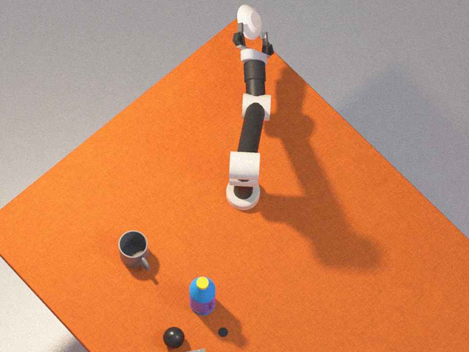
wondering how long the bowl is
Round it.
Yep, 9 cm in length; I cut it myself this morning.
9 cm
